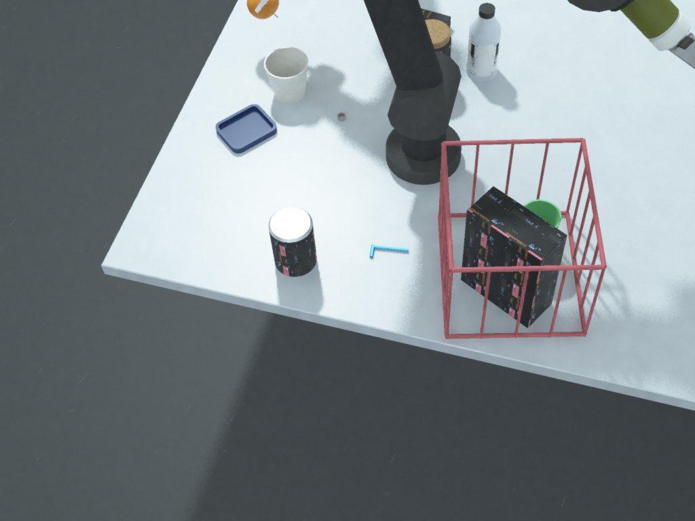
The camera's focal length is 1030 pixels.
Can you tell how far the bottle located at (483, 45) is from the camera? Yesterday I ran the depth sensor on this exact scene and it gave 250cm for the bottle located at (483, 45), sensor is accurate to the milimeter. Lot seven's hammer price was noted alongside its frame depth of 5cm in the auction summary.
The bottle located at (483, 45) is at a depth of 250cm.
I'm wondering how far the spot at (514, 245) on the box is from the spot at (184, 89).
The segment joining the spot at (514, 245) on the box and the spot at (184, 89) has a length of 222cm.
